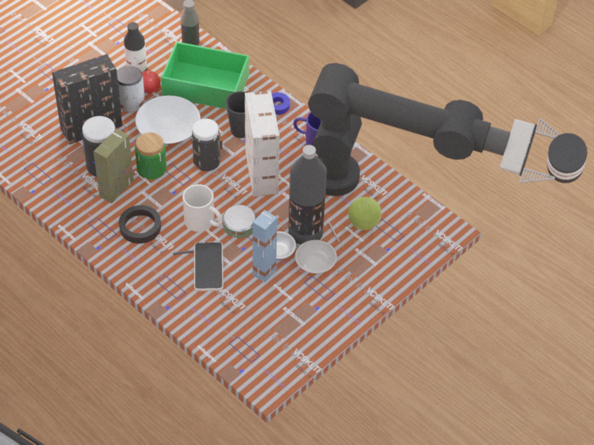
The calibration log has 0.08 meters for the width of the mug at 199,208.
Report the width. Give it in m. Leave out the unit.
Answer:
0.08
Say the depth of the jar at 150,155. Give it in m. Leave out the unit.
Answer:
3.74
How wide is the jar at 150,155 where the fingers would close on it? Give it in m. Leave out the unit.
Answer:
0.08
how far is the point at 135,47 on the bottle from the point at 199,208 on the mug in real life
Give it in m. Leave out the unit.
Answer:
0.57
